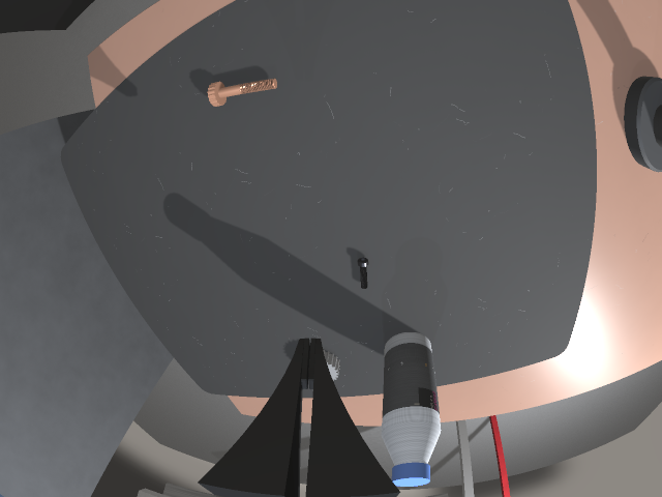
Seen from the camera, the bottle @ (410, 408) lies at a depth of 195 millimetres.
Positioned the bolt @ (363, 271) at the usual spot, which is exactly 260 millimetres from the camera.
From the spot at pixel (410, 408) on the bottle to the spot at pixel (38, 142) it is 718 millimetres.
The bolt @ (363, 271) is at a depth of 260 millimetres.
